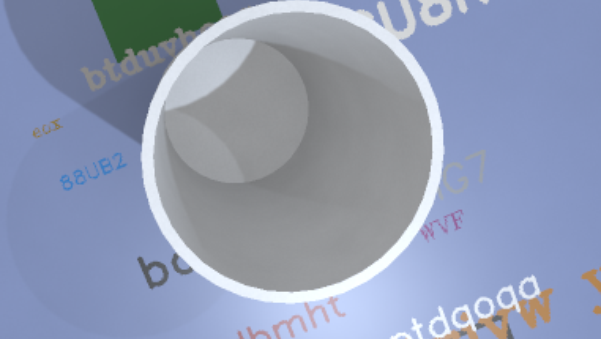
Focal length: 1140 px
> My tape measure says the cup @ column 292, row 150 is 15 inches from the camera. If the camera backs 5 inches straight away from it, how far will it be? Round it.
That comes to 20 inches.
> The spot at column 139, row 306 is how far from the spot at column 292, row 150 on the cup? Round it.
3 inches
